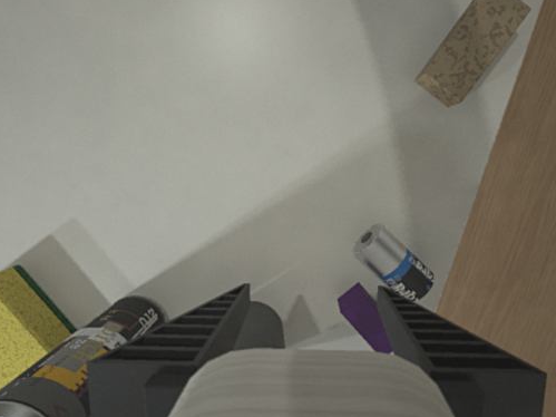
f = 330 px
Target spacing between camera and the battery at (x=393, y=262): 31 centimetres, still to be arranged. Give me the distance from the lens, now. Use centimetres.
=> 24.3 centimetres
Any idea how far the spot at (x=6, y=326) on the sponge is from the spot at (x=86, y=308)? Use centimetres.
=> 5.3 centimetres
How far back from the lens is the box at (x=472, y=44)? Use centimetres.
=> 22.2 centimetres
